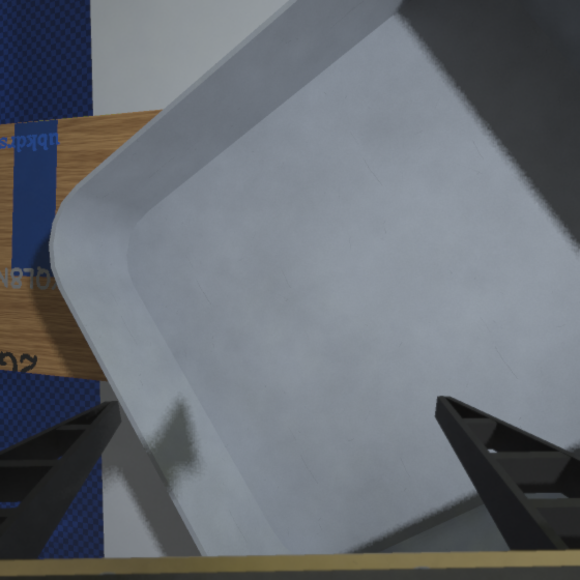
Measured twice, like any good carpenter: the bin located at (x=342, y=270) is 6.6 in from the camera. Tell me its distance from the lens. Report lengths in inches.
6.6 in

